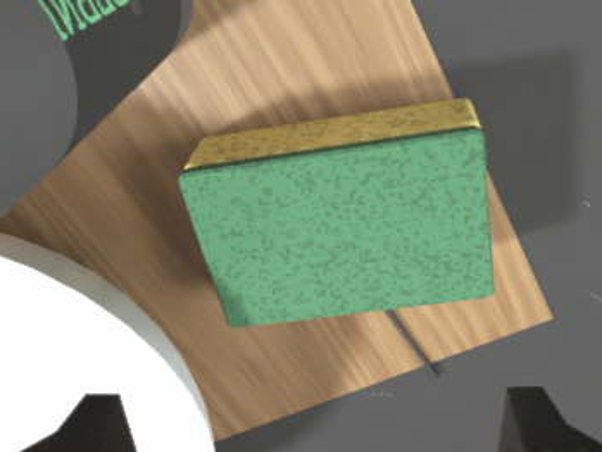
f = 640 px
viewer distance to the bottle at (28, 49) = 11.5 cm
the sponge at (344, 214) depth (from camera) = 20.9 cm
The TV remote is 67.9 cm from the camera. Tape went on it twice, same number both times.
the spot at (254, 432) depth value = 31.1 cm
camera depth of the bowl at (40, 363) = 29.4 cm
